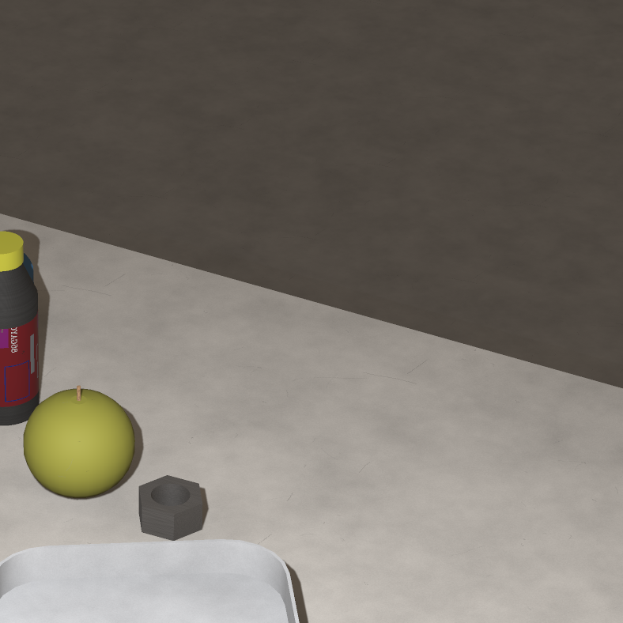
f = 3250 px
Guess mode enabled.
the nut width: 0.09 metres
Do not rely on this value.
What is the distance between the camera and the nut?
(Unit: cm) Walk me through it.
Real span: about 4.0 cm
Endpoints: (138, 507), (202, 507)
Span in the image = 202 - 138 = 64 px
Depth = focal length * real span / span in the image = 3250 * 4.0 / 64 = 203.1 cm
